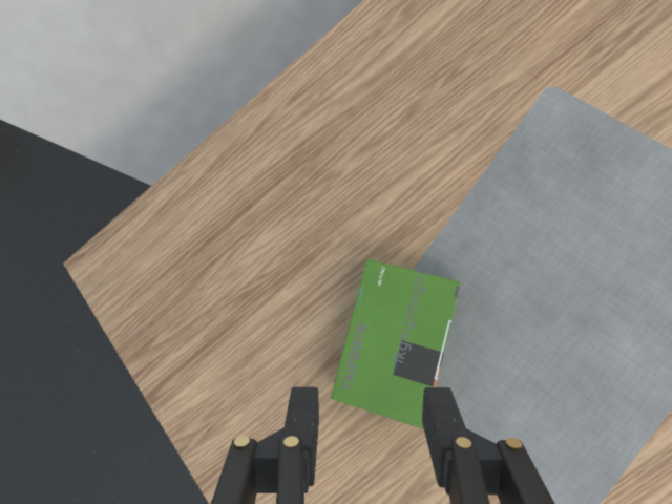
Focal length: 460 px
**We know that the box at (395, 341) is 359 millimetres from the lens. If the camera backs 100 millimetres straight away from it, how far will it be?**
459 millimetres

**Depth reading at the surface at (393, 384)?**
355 millimetres

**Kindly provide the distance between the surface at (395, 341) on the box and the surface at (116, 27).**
541 millimetres

